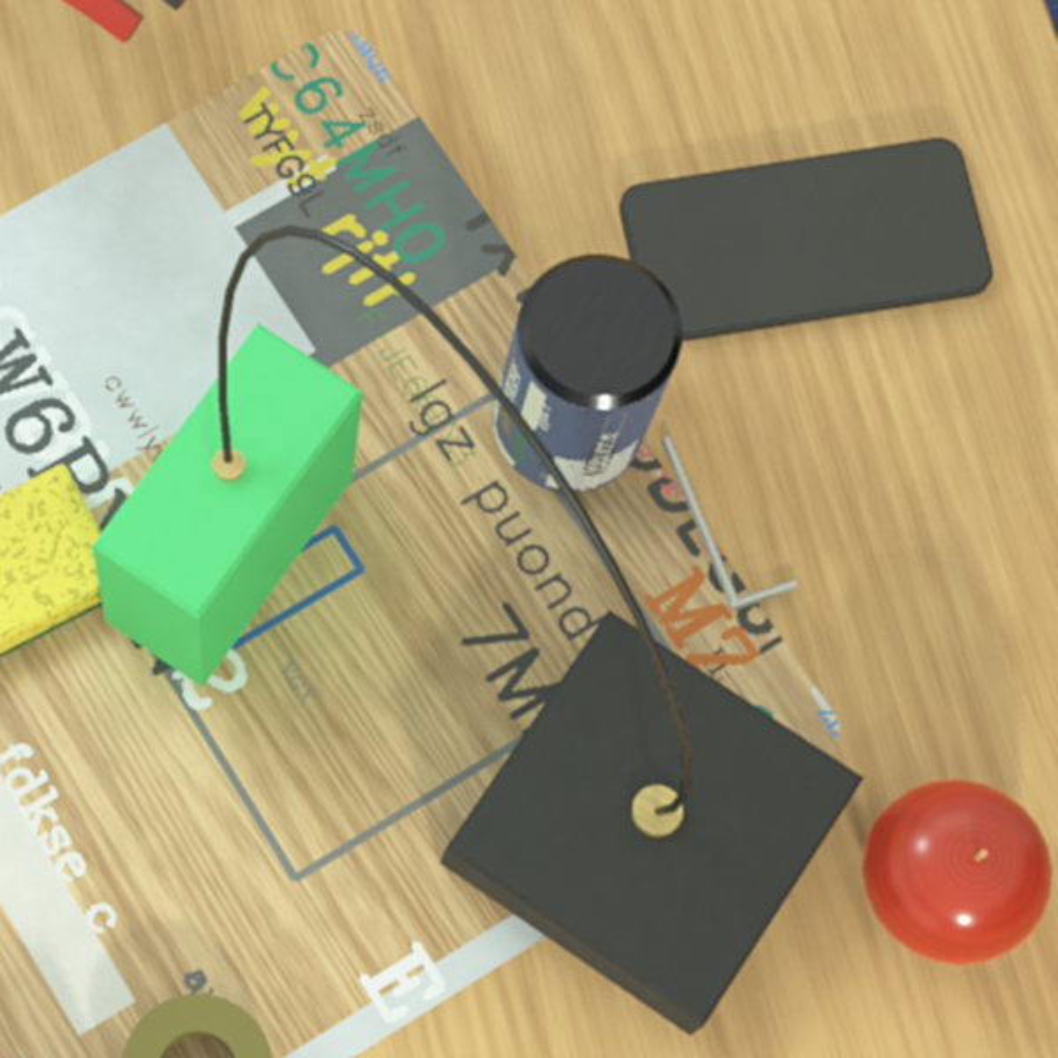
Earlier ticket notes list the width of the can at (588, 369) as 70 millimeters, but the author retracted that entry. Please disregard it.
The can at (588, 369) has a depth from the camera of 1114 millimeters.
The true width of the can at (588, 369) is 63 millimeters.
